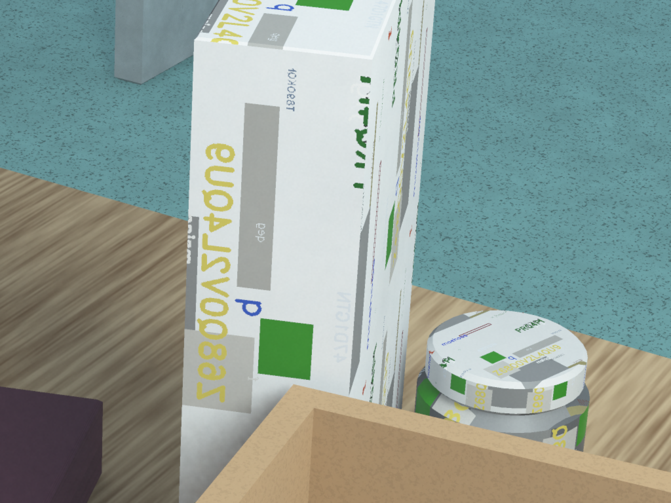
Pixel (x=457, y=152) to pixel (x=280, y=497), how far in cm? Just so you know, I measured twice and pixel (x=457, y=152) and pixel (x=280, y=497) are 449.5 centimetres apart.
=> 449.5 centimetres
